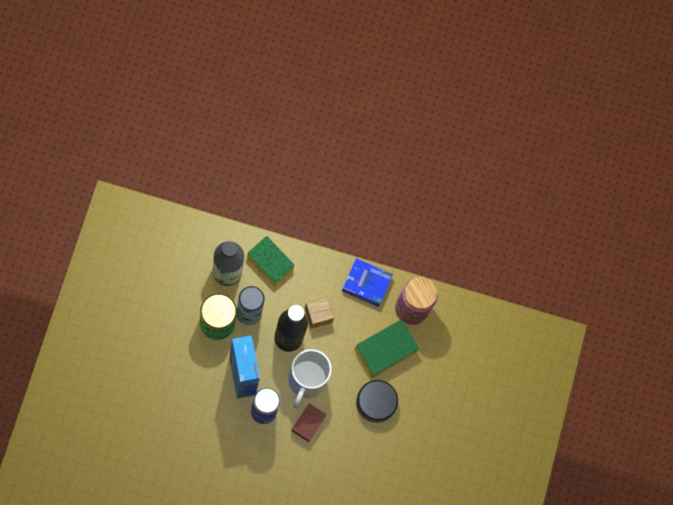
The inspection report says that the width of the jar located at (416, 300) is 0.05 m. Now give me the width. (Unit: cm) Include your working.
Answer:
Actual span = 5.0 cm (from the question)
So the width is 5.0 cm.
